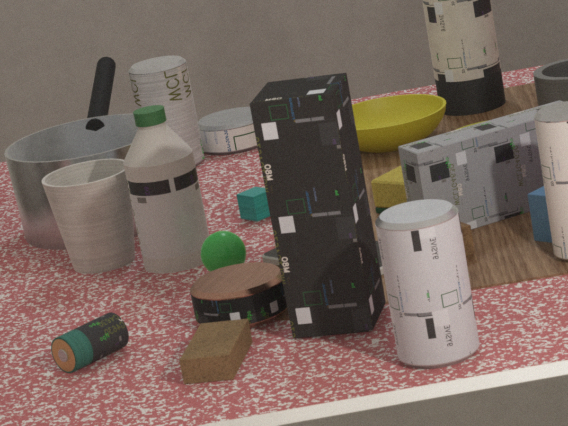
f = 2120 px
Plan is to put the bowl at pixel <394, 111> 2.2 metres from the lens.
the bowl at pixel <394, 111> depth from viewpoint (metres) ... 2.4
